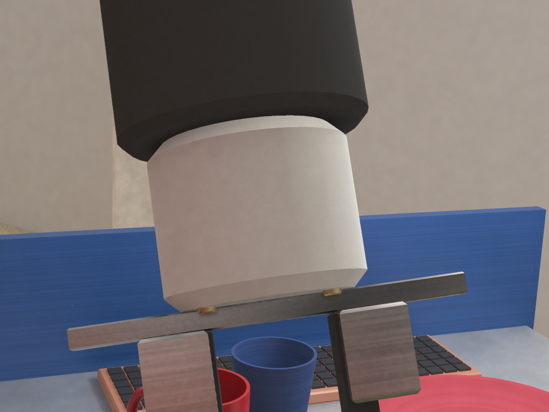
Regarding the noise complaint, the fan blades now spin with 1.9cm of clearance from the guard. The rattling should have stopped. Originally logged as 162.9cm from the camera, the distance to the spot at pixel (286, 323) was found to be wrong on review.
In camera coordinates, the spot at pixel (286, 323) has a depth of 124.2cm.
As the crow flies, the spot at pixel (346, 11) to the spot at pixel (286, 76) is 3.4cm.
